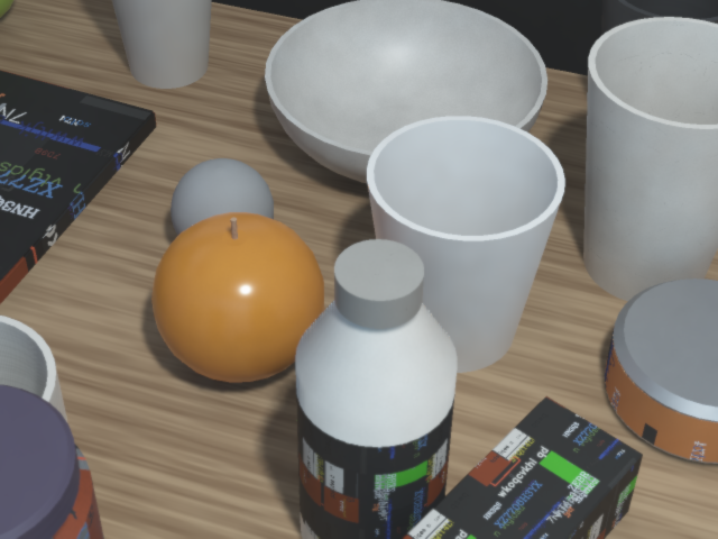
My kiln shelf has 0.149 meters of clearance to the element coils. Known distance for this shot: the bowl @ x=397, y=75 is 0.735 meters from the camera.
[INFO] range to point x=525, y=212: 0.577 meters
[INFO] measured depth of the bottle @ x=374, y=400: 0.434 meters
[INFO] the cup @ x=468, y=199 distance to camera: 0.593 meters
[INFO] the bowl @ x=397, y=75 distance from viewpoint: 0.735 meters
